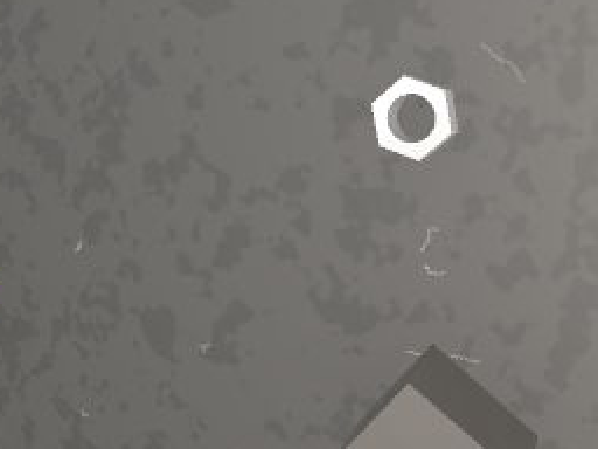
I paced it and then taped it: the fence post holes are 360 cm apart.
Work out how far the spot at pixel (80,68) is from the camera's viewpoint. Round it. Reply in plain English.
Approximately 15 cm.
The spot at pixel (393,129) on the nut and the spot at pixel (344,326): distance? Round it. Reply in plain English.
Around 4 cm.
